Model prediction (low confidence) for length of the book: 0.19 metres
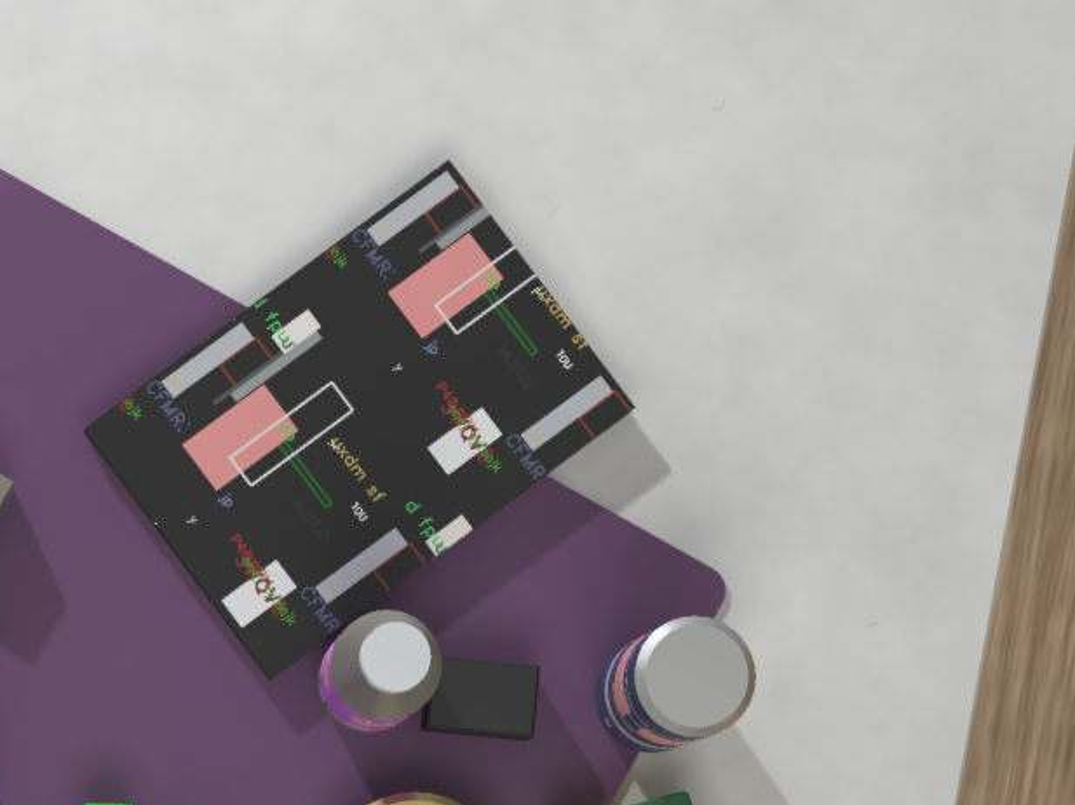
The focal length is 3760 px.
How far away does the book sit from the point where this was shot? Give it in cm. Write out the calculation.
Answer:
Real span ≈ 21.3 cm
Endpoints: (177, 554), (540, 284)
Span in the image = √((540 − 177)² + (554 − 284)²) = 452 px
Distance from the camera = focal length × real span ÷ span in the image = 3760 × 21.3 ÷ 452 = 177.2 cm
